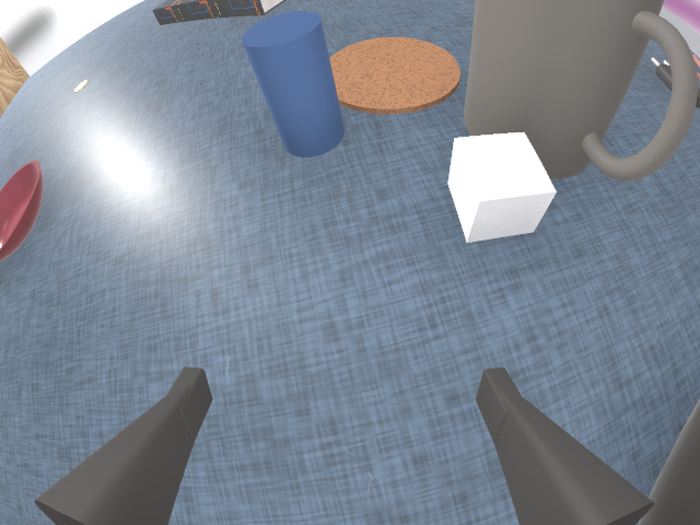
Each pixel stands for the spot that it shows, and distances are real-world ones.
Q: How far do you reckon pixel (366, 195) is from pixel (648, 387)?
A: roughly 15.8 centimeters
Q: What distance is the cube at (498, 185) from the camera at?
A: roughly 11.5 centimeters
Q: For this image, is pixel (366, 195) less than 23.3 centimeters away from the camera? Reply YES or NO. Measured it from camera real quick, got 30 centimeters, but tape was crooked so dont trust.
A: YES
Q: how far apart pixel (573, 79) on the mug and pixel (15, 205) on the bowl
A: roughly 41.9 centimeters
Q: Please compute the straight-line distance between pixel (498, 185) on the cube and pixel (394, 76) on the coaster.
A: roughly 12.3 centimeters
